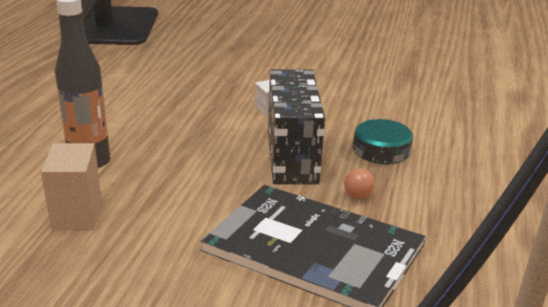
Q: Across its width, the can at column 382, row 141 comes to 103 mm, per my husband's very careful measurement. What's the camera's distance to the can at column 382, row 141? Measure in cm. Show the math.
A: Real size ~ 10.3 cm (your figure)
Edge pixels: (353, 137), (411, 145)
Apparent size = sqrt((411 - 353)**2 + (145 - 137)**2) = 59 px
Focal length ~ 690 px
Distance = focal length * real size / apparent size = 690 * 10.3 / 59 = 120.5 cm
